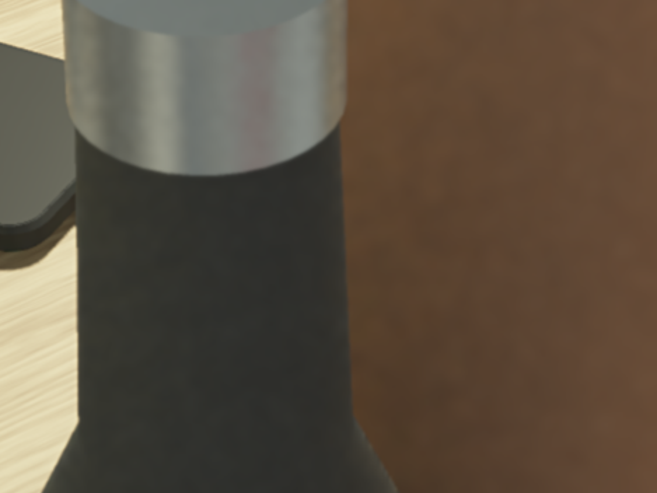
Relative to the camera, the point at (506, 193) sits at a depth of 41.7cm.
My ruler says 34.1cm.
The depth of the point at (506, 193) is 34.1cm.
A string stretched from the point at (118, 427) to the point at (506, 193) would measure 6.7cm.
